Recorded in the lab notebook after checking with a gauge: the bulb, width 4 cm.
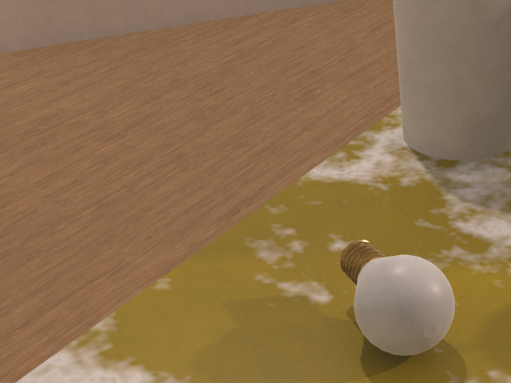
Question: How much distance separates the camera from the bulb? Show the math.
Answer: Real size ~ 4.0 cm (given)
Opposite edges: (356, 289), (452, 320)
Size in pixels = sqrt((452 - 356)**2 + (320 - 289)**2) = 101 px
Focal length ~ 920 px
Distance from the camera = focal length * real size / size in pixels = 920 * 4.0 / 101 = 36.4 cm
